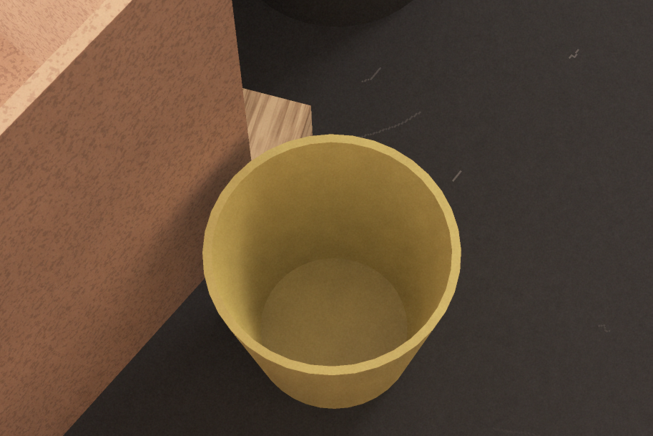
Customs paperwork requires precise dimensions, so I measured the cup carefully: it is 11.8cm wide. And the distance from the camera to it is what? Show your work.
Actual size ≈ 11.8 cm, as given
Edge pixels: (224, 188), (429, 333)
Apparent size = √((429 − 224)² + (333 − 188)²) = 251 px
Focal length ≈ 1890 px
Distance = focal length × actual size ÷ apparent size = 1890 × 11.8 ÷ 251 = 88.9 cm
